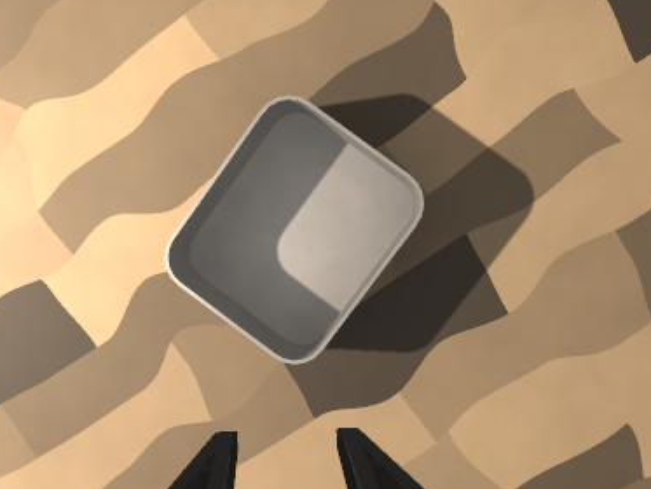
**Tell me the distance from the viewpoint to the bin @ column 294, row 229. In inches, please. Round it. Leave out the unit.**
19

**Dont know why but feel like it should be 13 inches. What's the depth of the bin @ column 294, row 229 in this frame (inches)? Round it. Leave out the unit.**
19

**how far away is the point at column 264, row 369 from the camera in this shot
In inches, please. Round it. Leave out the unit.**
20

